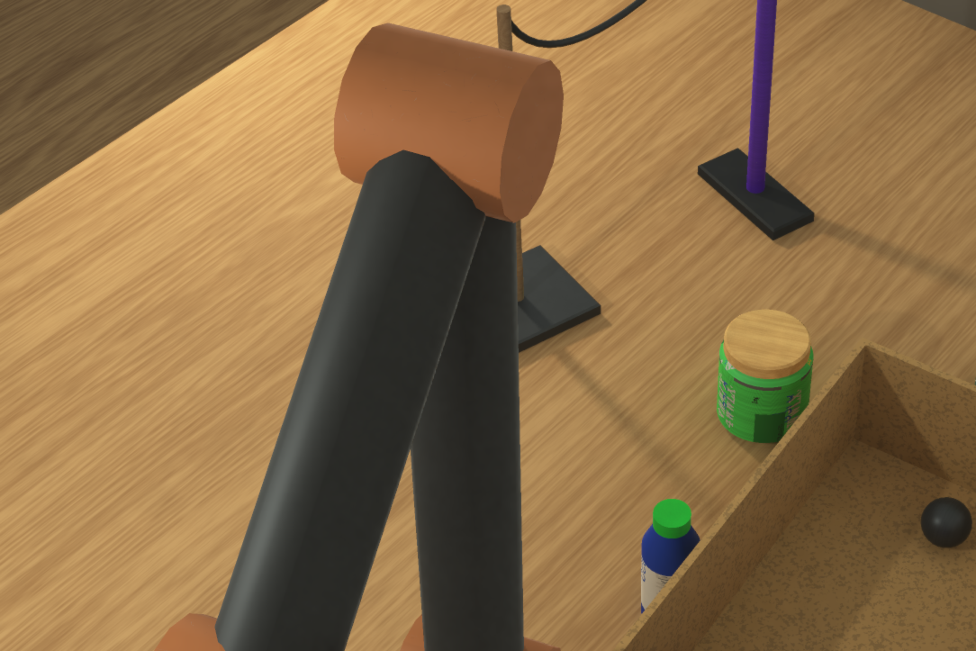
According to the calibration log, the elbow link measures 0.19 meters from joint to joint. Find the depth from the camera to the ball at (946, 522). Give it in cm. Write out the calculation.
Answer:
Real size ≈ 4.2 cm
Edge pixels: (921, 522), (971, 522)
Apparent size = 971 - 921 = 50 px
Focal length ≈ 1970 px
Depth = focal length × real size / apparent size = 1970 × 4.2 / 50 = 165.5 cm
